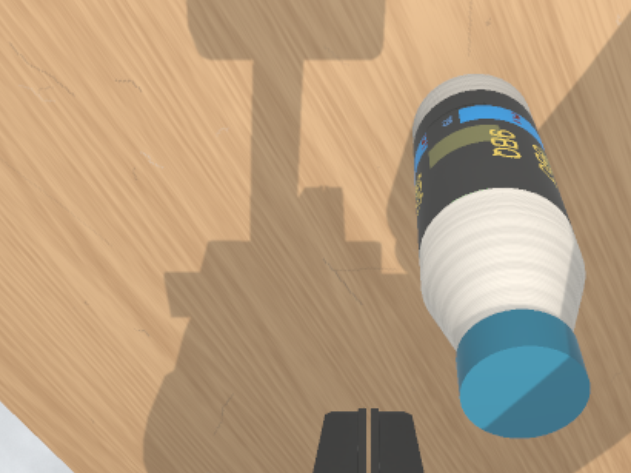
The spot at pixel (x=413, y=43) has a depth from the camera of 27.7 centimetres.
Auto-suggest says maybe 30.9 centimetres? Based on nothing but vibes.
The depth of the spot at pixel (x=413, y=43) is 27.7 centimetres.
